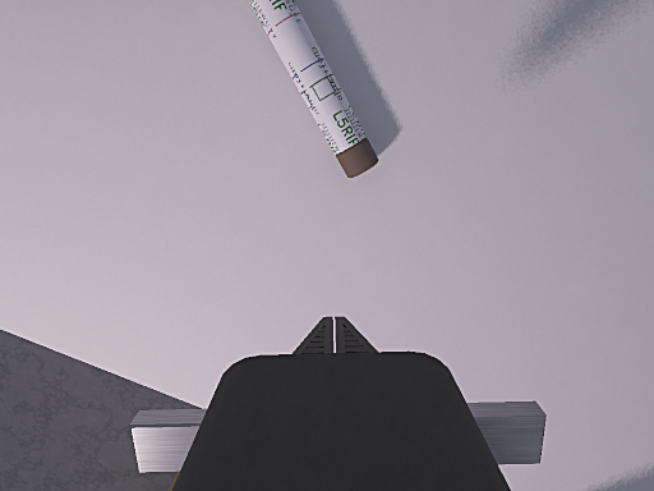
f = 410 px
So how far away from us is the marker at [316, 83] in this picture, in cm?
roughly 19.9 centimetres

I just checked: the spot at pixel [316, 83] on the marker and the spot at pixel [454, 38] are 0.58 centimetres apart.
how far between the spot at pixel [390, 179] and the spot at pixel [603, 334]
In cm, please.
roughly 16.8 centimetres

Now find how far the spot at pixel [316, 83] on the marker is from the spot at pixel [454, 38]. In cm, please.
About 7.6 centimetres, going by the photo. Is 0.58 centimetres a typo?

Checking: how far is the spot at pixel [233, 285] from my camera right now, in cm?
roughly 24.8 centimetres

